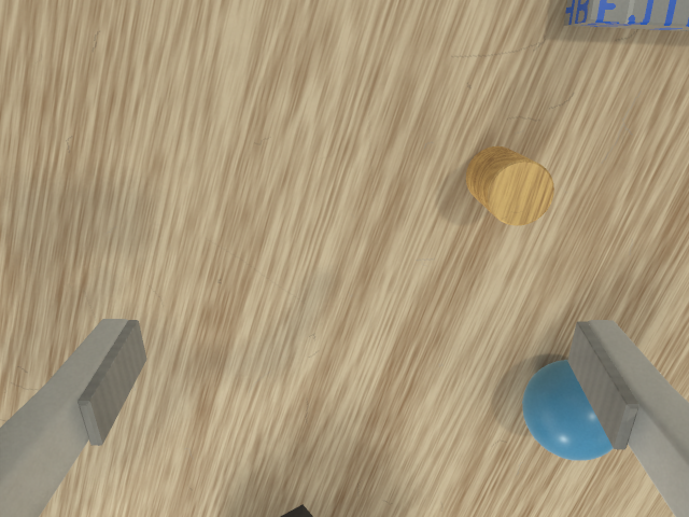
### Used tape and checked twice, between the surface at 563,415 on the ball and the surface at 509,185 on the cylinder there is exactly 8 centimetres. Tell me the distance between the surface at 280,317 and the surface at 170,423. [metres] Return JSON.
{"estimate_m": 0.063}

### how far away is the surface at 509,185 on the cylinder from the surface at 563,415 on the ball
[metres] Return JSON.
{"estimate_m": 0.08}

